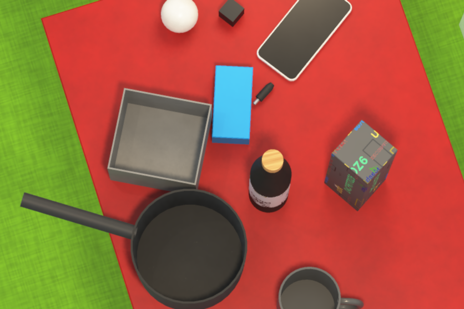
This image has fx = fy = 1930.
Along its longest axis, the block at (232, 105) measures 0.4 ft.
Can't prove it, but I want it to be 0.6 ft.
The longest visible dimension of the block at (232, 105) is 0.4 ft.
